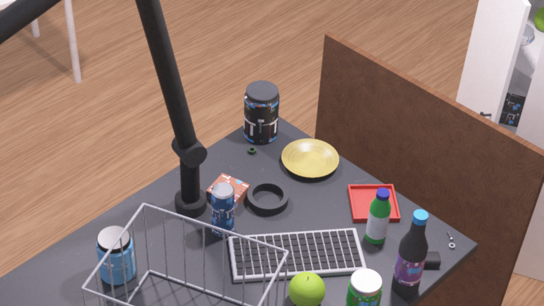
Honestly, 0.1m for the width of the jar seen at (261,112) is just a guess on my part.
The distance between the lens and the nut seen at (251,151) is 2.31m.
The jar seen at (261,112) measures 0.09m across.
